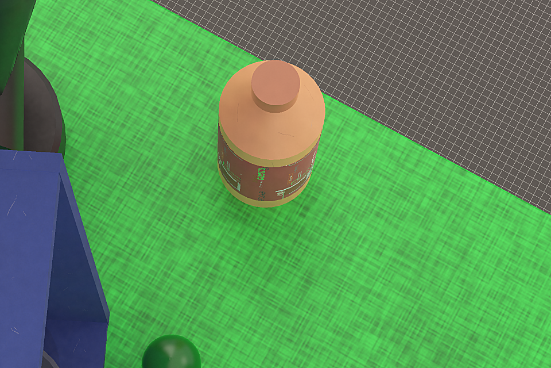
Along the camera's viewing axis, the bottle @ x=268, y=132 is 0.834 meters out.
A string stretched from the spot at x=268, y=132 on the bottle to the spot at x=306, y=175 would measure 0.091 meters.
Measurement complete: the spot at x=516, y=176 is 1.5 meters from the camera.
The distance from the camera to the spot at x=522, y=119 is 1.522 meters.
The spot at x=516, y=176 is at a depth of 1.5 meters.
